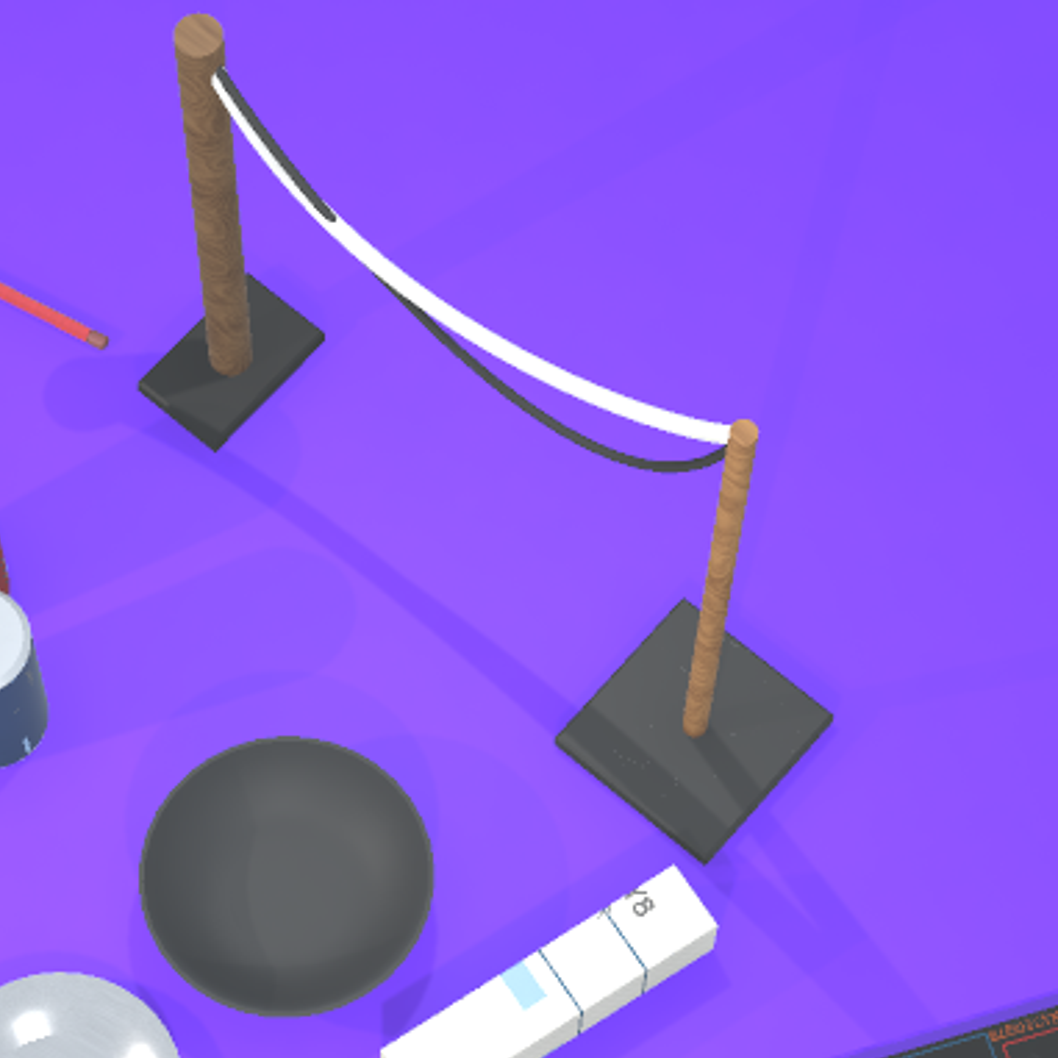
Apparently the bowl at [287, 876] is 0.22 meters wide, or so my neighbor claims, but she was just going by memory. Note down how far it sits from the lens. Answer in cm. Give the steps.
Physical size ≈ 16.2 cm
Endpoints: (185, 979), (389, 775)
Size in pixels = √((389 - 185)² + (979 - 775)²) = 288 px
Focal length ≈ 4030 px
Depth = focal length × physical size / size in pixels = 4030 × 16.2 / 288 = 226.7 cm
